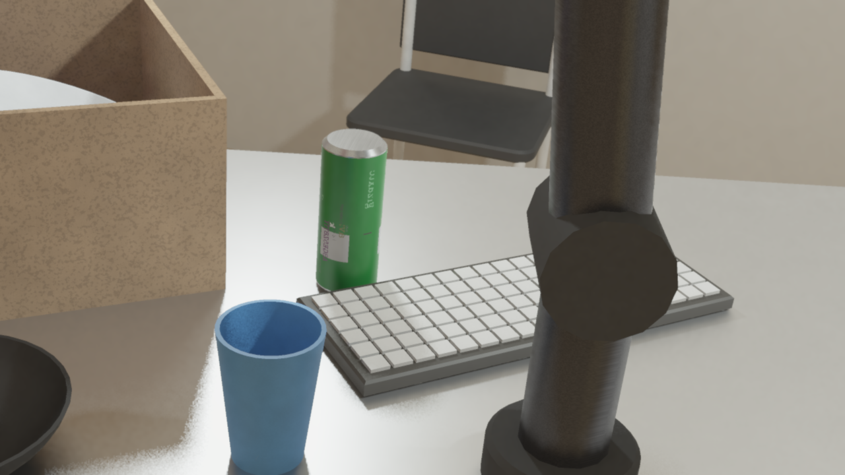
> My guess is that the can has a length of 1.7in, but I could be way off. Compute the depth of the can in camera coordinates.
Around 34.8in.
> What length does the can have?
Around 5.2in.
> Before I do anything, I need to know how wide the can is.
Around 2in.
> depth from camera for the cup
Around 26.4in.
